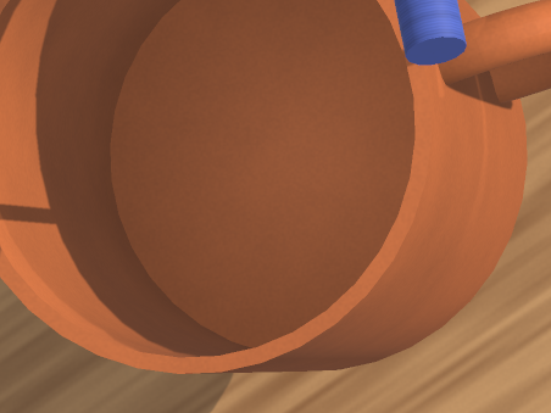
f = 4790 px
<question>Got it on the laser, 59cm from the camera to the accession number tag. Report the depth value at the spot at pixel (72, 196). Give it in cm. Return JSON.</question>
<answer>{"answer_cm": 95}</answer>
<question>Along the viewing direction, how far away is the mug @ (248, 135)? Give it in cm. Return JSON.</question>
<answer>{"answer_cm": 98.1}</answer>
